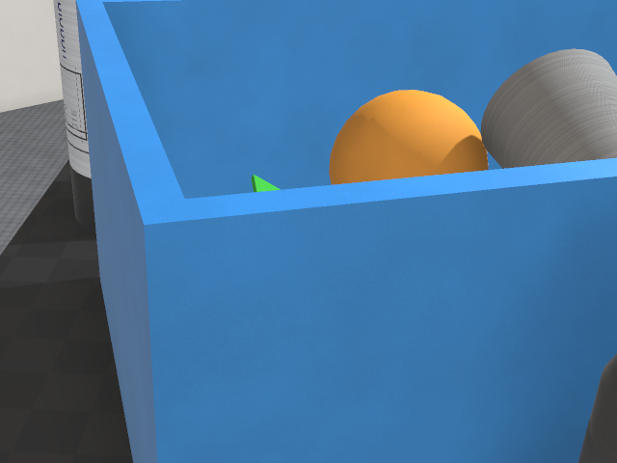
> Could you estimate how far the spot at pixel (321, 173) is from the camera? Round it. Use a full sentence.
The z-distance from the camera to the spot at pixel (321, 173) is 50 centimetres.
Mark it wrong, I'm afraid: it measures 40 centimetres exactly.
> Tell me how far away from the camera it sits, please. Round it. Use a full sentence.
The z-distance from the camera to the spot at pixel (321, 173) is 40 centimetres.
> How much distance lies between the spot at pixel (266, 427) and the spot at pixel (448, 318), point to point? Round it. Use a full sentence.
Measured in 3D, the distance from the spot at pixel (266, 427) to the spot at pixel (448, 318) is 5 centimetres.
